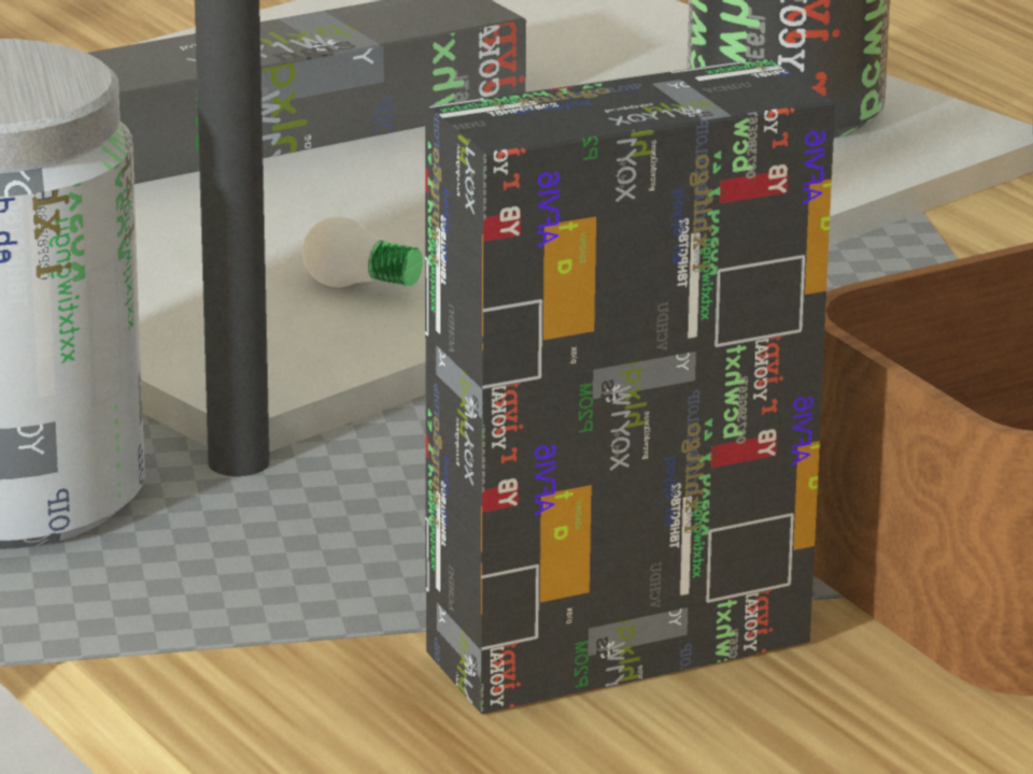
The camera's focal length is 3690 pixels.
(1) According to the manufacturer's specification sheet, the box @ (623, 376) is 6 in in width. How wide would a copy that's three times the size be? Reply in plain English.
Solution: It works out to 18 in.
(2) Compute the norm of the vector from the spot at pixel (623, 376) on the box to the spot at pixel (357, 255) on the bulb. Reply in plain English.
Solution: It comes to 14.6 in.
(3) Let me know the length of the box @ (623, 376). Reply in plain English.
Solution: 9.3 in.
